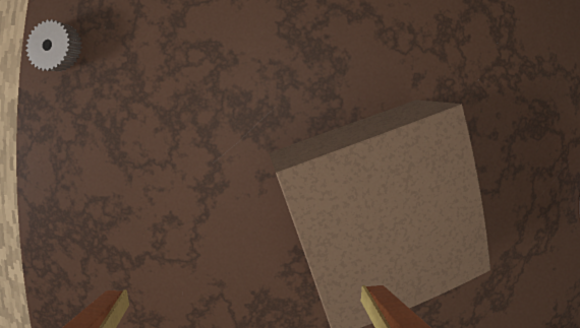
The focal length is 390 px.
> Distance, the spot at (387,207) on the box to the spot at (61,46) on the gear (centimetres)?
25.1 centimeters.
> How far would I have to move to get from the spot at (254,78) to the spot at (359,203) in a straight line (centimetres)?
12.1 centimeters.
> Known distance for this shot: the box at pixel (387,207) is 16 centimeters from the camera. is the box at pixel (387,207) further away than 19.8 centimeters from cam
No.
